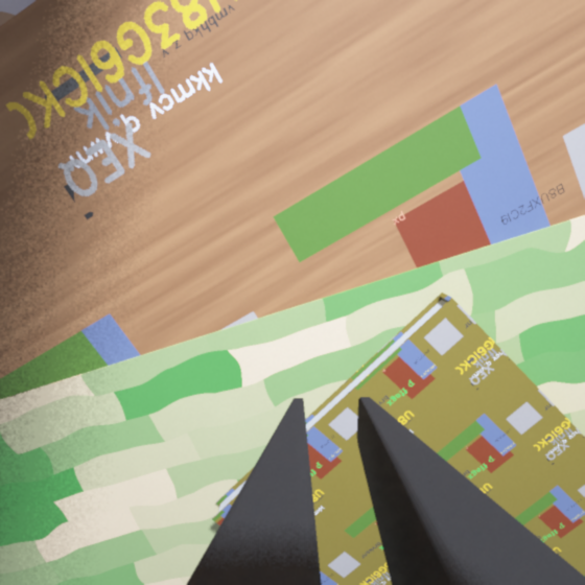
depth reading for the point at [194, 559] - 18.2cm
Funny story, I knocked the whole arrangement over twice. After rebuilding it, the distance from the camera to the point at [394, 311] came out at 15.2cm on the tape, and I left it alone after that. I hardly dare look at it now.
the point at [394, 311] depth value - 15.2cm
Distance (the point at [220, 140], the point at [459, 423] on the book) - 16.2cm
